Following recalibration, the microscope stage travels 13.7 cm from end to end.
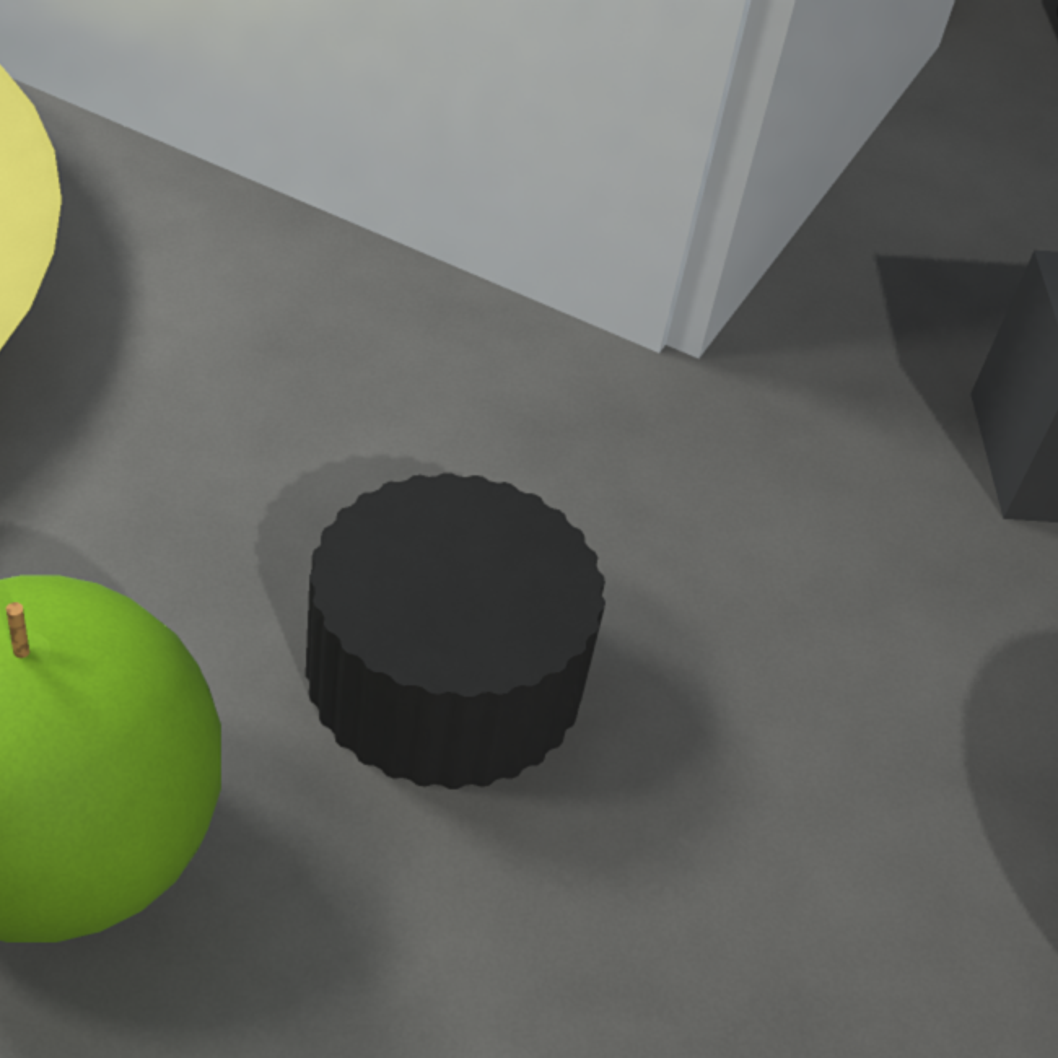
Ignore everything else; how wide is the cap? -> Just about 5.1 cm.
